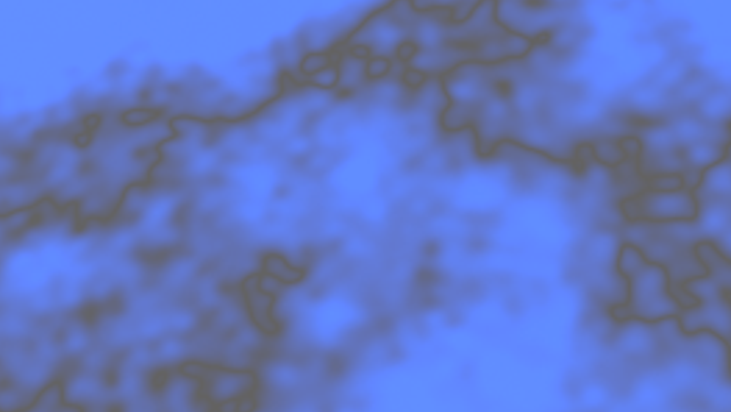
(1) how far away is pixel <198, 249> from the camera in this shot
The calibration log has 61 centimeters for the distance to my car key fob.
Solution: Roughly 21.1 centimeters
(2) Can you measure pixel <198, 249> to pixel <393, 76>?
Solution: Roughly 4.5 centimeters
